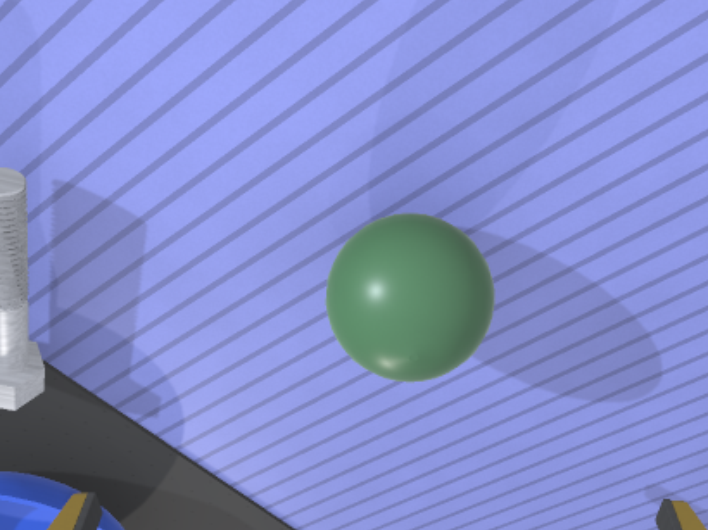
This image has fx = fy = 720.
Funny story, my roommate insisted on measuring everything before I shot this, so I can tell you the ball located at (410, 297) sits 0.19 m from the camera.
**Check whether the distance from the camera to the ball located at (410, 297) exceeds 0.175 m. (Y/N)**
Y

